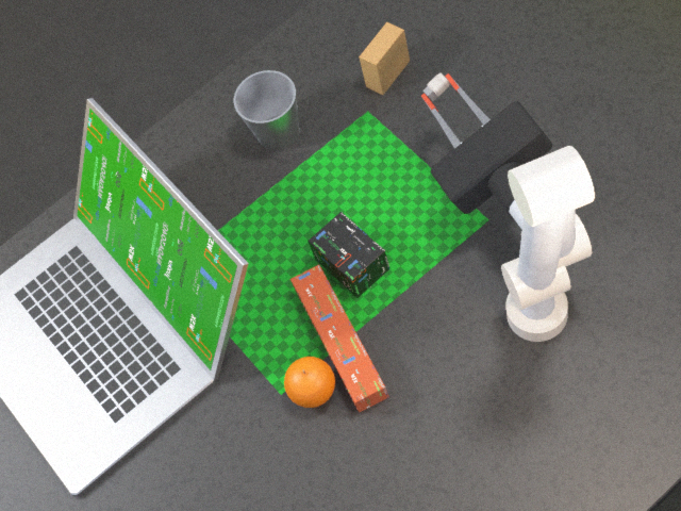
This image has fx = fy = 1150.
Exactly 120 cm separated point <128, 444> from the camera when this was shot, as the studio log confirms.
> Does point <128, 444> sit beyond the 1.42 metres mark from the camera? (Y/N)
N
